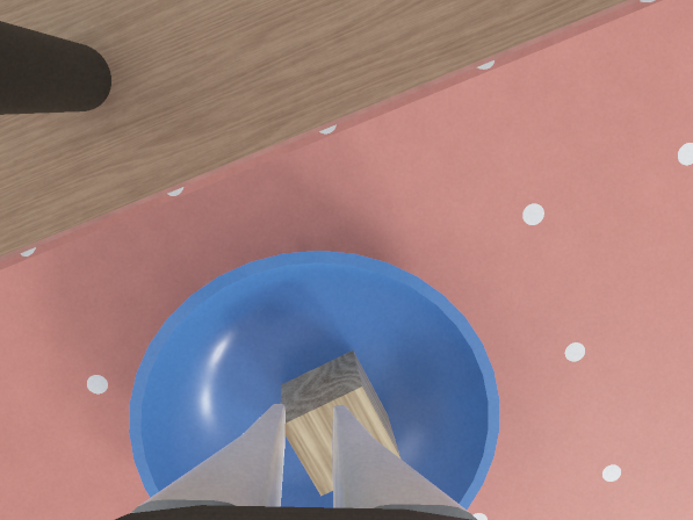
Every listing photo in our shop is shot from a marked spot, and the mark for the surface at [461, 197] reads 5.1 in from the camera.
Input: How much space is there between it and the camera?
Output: 5.1 in from the camera.
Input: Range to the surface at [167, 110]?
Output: The depth is 25.4 in.
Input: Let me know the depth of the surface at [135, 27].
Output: 24.5 in from the camera.
